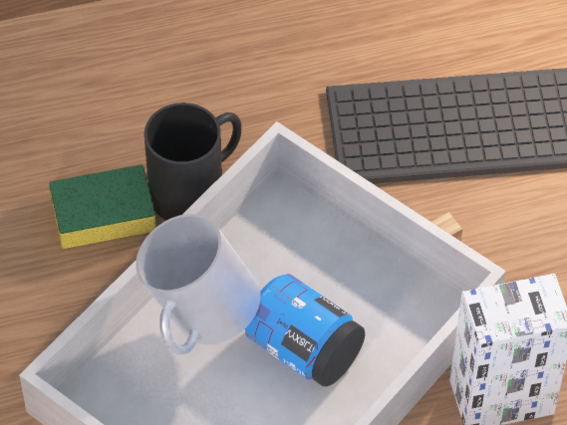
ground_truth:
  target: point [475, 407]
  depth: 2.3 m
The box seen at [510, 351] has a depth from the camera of 2.2 m.
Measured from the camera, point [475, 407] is 2.3 m away.
